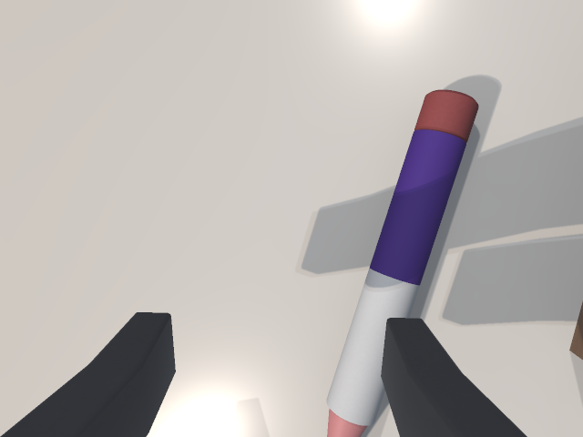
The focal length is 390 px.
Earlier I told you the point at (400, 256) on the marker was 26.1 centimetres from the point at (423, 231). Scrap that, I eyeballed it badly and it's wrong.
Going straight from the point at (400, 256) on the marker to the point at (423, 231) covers 1 centimetre.
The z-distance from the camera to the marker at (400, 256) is 11.3 centimetres.
